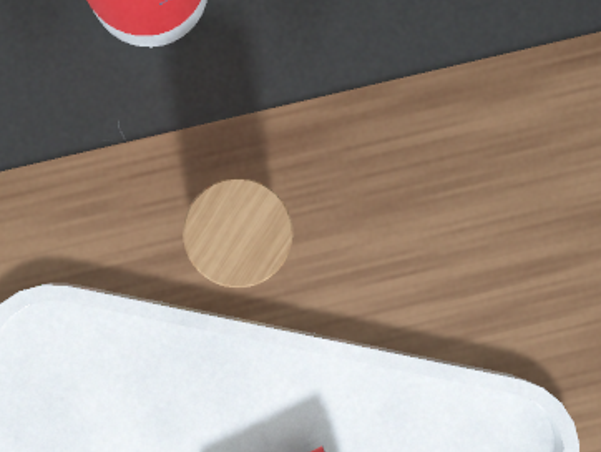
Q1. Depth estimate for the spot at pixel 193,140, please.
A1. Maybe 259 mm.

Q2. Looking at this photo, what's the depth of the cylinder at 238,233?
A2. 198 mm or so.

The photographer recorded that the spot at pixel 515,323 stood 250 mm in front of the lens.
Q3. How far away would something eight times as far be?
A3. It works out to 2000 mm.

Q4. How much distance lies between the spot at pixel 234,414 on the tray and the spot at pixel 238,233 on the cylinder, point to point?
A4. 85 mm

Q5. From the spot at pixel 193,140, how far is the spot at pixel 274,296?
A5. It comes to 63 mm.

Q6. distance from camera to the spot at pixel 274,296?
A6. Depth: 240 mm.

